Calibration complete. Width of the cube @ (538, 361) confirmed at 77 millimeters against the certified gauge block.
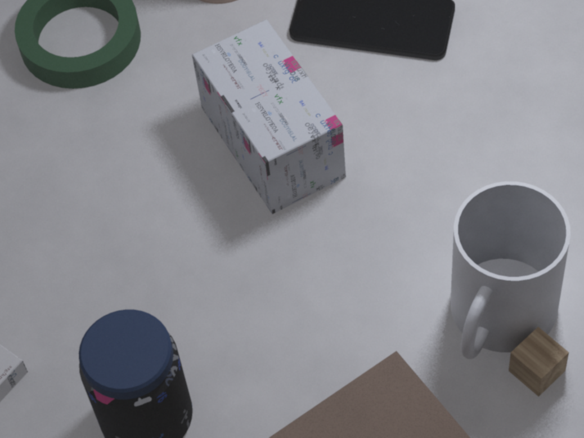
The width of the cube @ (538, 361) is 77 millimeters.
